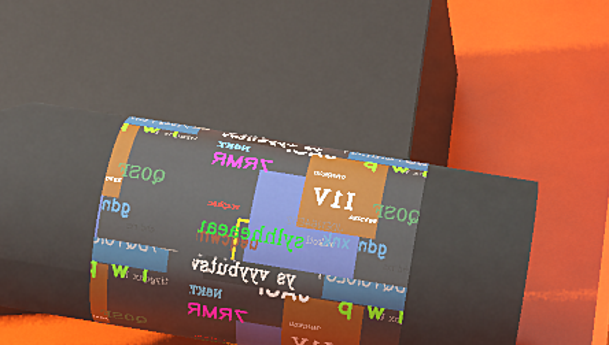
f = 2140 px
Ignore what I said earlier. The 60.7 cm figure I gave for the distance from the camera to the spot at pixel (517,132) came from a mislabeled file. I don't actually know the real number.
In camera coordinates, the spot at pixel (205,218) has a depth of 74.4 cm.
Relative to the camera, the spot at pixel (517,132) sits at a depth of 91.4 cm.
